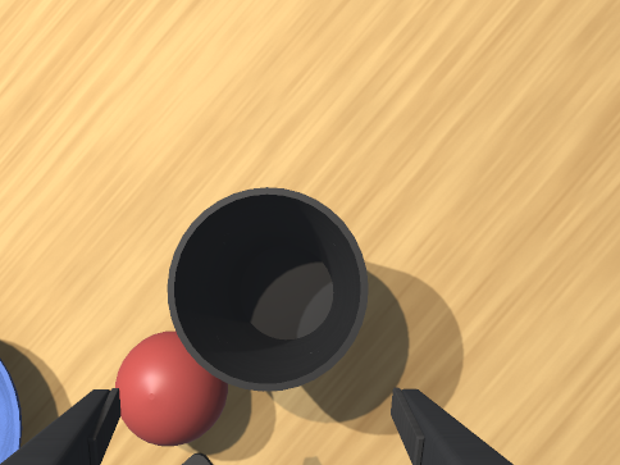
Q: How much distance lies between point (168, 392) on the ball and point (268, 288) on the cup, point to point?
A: About 81 mm.
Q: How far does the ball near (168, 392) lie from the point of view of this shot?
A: About 220 mm.
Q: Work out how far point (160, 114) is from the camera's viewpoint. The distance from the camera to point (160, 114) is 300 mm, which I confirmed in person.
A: 300 mm.
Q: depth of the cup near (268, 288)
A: About 276 mm.
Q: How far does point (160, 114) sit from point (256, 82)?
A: About 62 mm.
